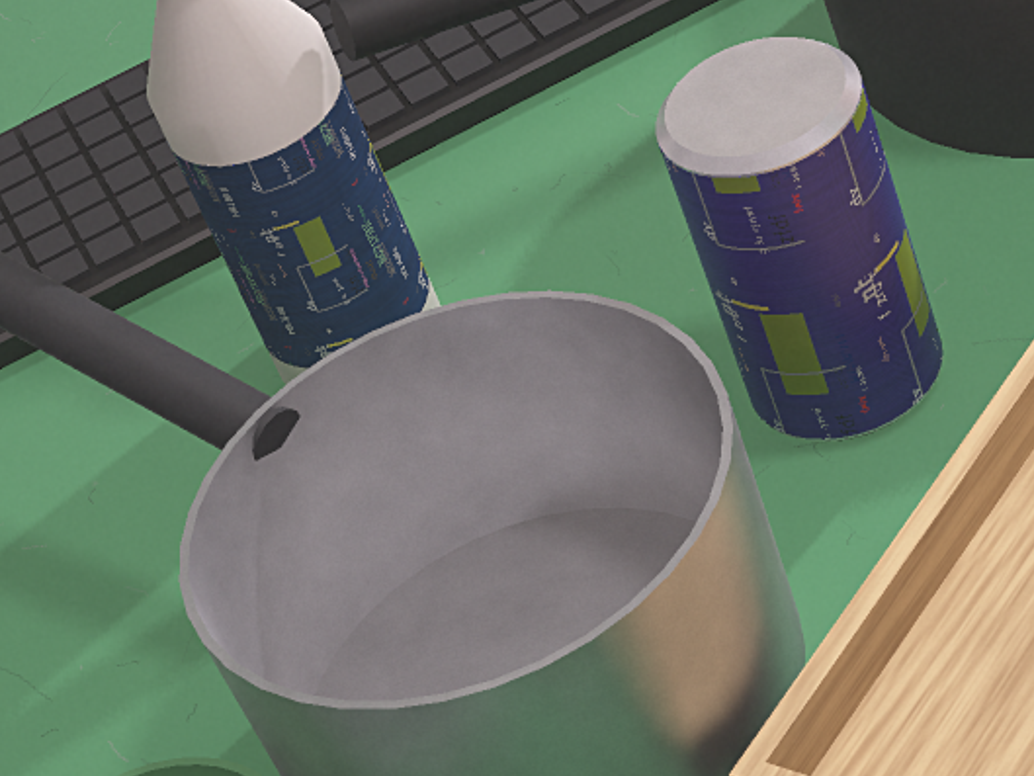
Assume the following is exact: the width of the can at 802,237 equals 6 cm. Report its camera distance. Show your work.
Physical span = 6.0 cm (given)
Opposite edges: (705, 272), (900, 207)
Span in pixels = sqrt((900 - 705)**2 + (272 - 207)**2) = 206 px
Focal length ~ 3340 px
Depth = focal length * physical span / span in pixels = 3340 * 6.0 / 206 = 97.3 cm
